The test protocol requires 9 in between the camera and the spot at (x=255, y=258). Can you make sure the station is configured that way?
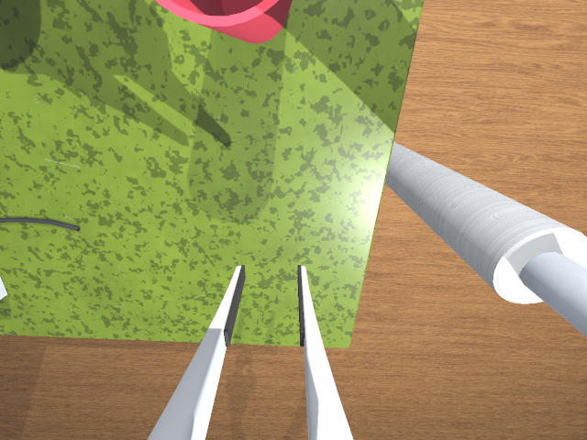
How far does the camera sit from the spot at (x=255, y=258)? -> 10.9 in
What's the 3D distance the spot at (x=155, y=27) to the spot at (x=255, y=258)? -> 8.1 in
